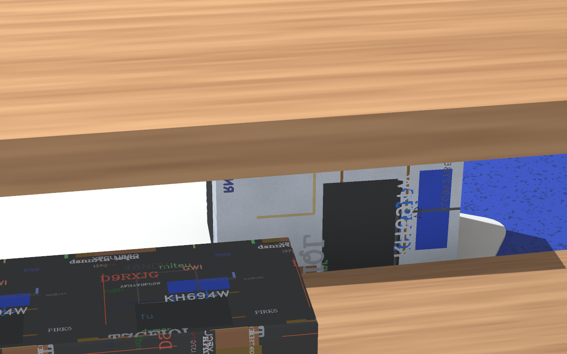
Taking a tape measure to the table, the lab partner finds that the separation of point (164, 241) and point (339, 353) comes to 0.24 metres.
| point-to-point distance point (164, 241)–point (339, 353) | 0.24 metres. |
